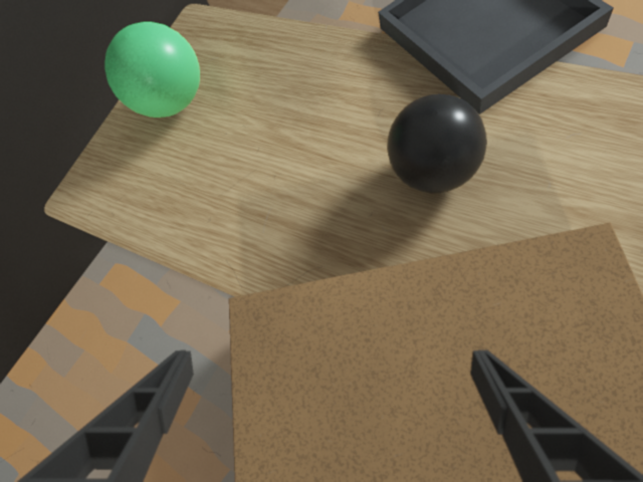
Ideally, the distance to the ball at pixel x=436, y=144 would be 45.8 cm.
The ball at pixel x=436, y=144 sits 24.9 cm from the camera.
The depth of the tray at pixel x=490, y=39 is 33 cm.
